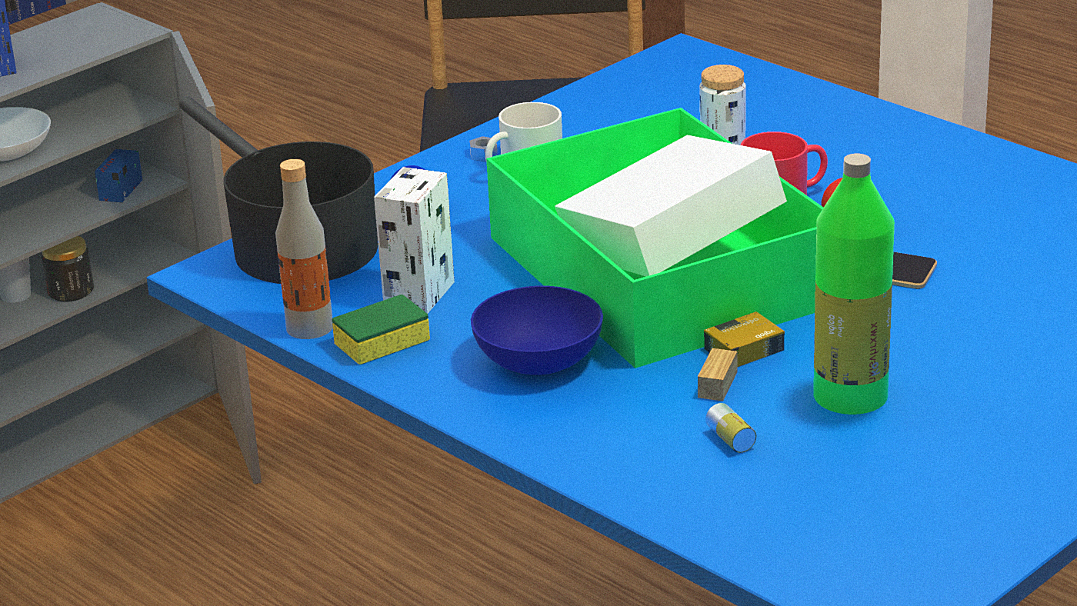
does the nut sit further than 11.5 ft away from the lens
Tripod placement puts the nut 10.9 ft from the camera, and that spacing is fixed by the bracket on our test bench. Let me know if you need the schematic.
no
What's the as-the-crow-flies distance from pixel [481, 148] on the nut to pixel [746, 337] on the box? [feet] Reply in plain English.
2.2 ft
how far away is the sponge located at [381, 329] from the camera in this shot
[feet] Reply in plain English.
That's 9.3 ft.
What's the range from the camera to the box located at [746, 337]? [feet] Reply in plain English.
9.2 ft.
